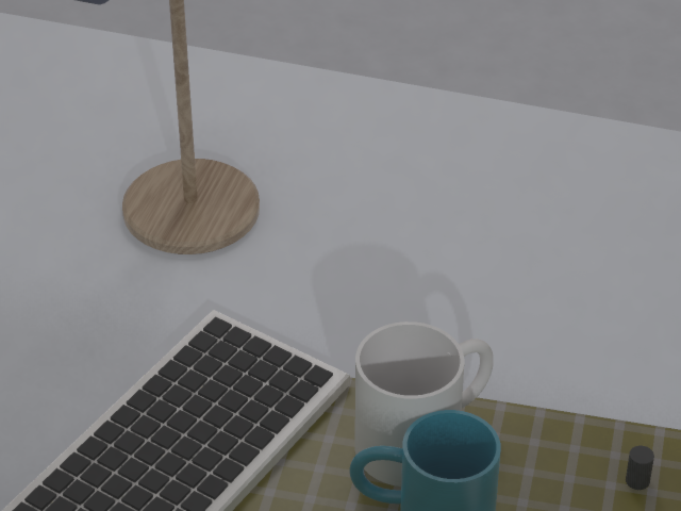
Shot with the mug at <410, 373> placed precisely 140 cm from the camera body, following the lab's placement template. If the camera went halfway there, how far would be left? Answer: 70 cm
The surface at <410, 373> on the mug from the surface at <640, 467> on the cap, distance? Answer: About 19 cm
